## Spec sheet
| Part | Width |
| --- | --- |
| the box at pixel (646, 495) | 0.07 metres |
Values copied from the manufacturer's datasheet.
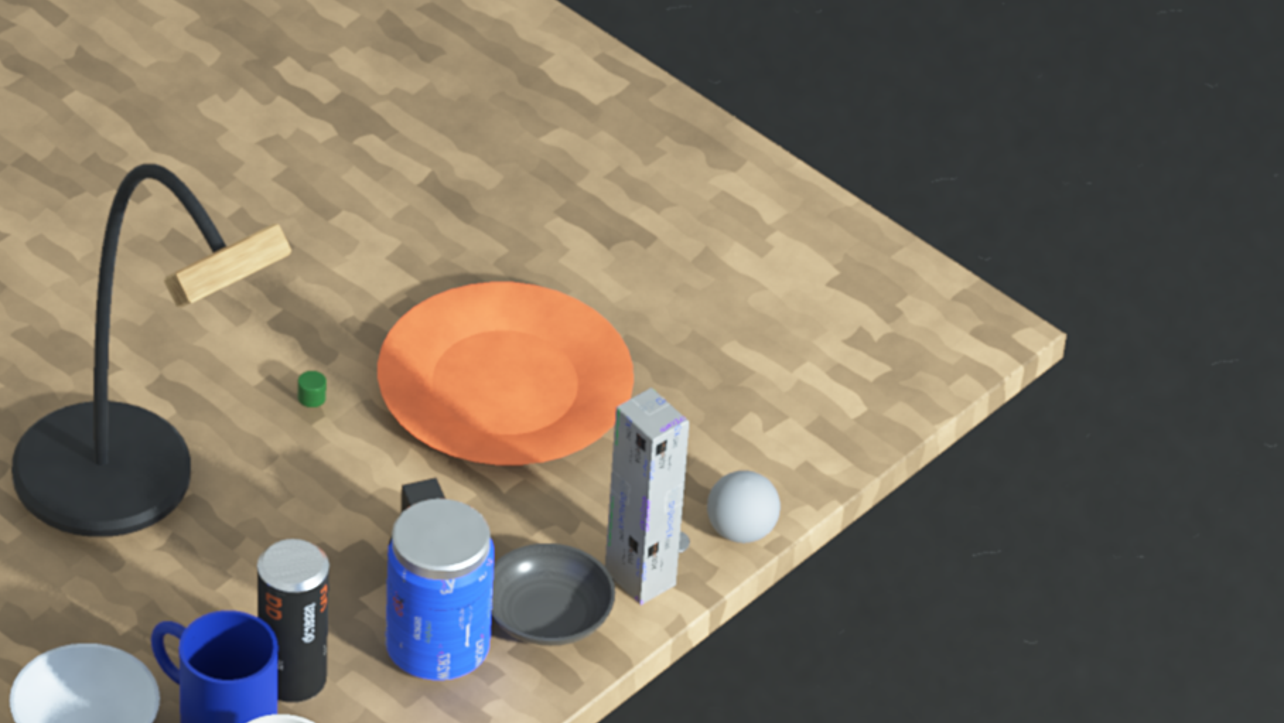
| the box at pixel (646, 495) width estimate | 0.07 metres. |
